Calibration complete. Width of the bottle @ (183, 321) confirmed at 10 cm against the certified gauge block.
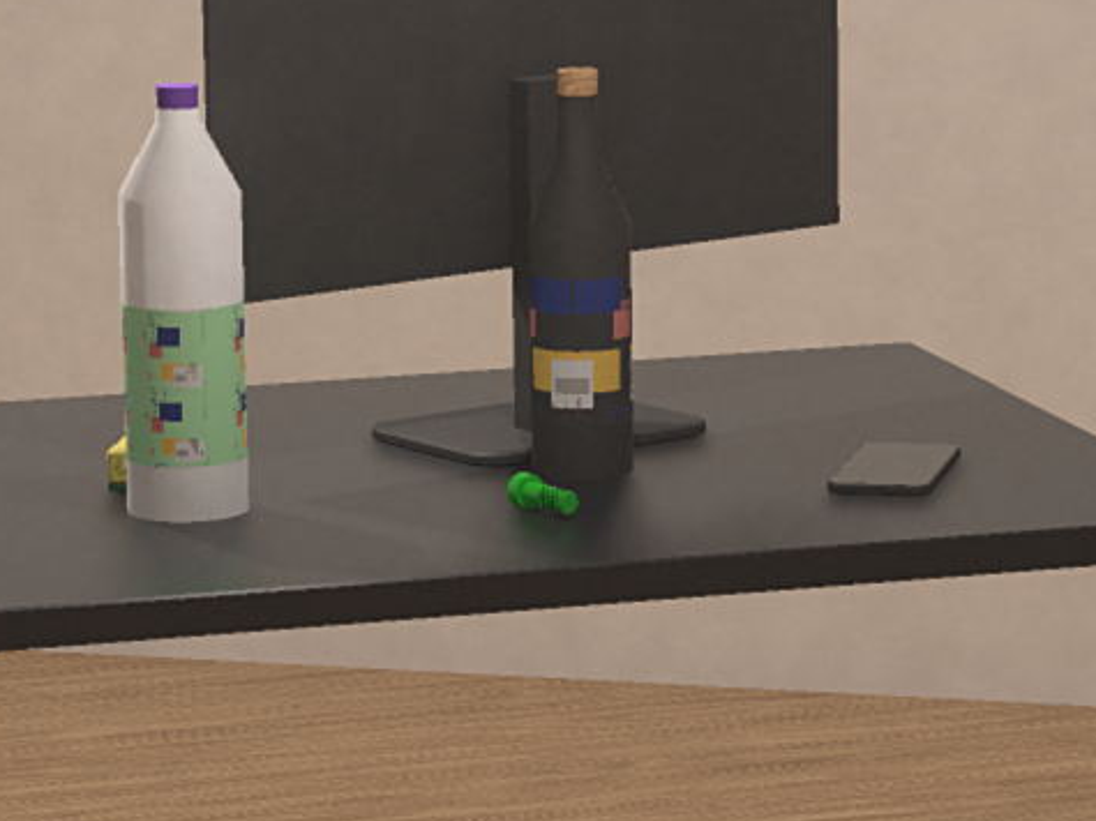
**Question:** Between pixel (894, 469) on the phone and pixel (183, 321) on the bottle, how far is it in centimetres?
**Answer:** Roughly 63 cm.

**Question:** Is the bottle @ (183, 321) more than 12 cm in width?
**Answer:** No.

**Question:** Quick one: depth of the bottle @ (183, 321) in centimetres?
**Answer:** Roughly 507 cm.

